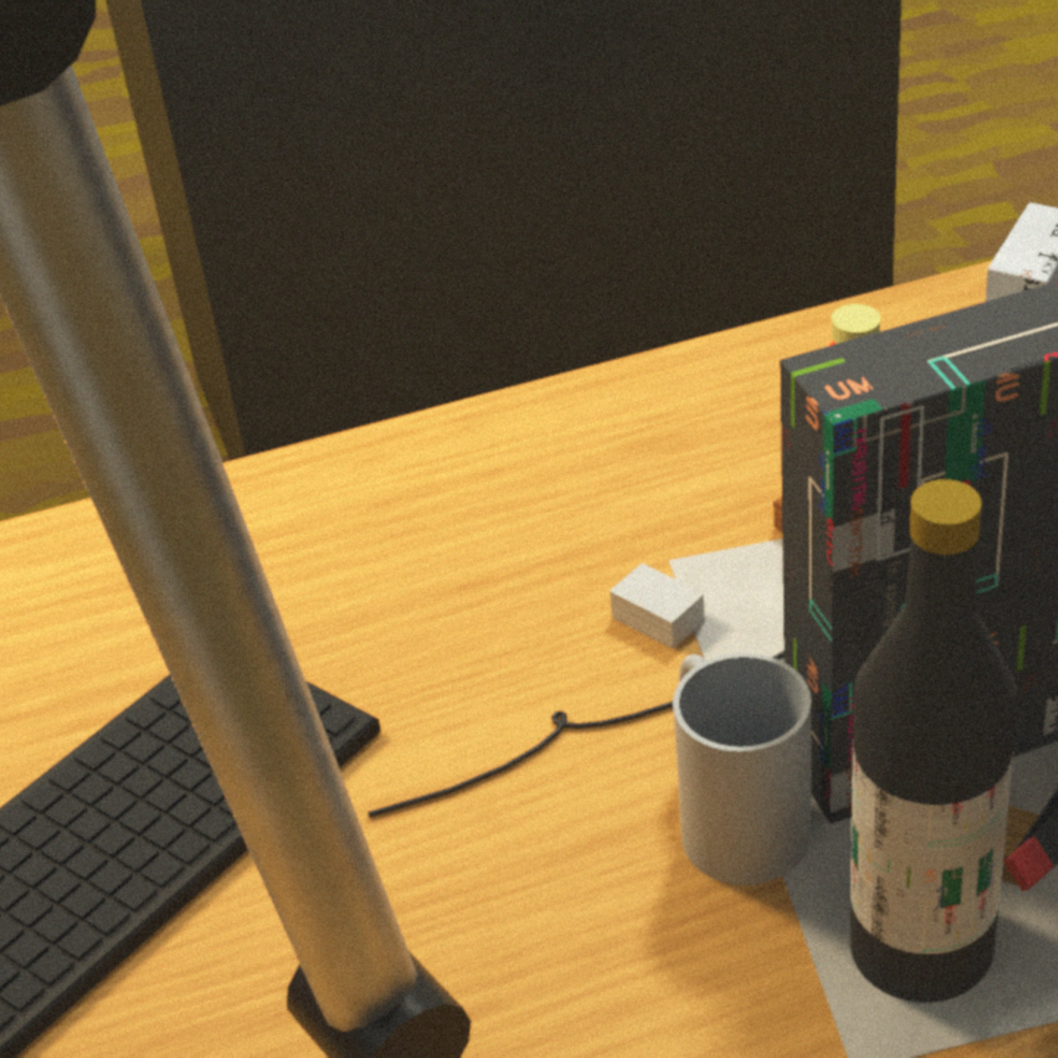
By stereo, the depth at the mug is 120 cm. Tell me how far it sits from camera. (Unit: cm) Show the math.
Depth = 120.0 cm, as given
There's nothing to calculate: the depth is 120.0 cm.
